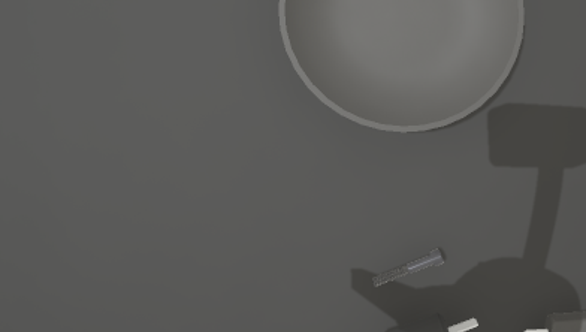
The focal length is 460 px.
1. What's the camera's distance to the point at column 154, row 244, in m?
0.282m.
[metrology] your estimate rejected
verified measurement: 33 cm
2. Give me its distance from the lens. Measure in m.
0.33m.
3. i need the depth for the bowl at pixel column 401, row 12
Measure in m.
0.272m.
